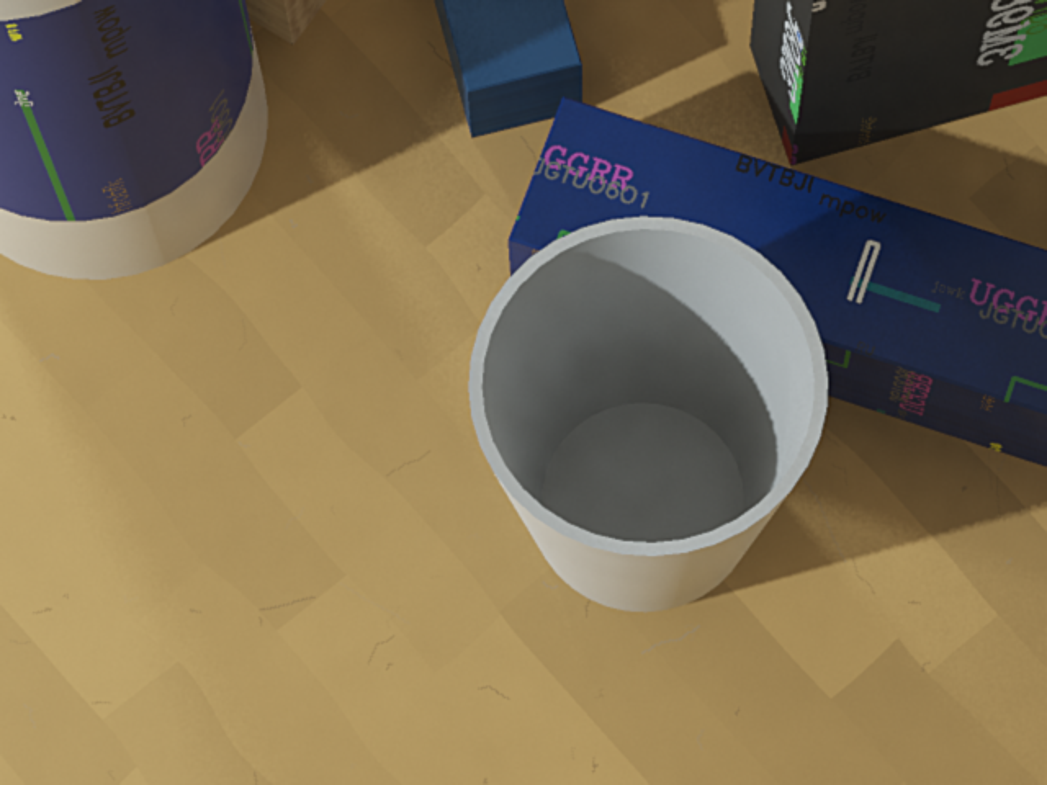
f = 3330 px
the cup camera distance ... 83.9 centimeters.
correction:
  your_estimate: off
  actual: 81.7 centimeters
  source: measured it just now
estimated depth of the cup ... 81.7 centimeters.
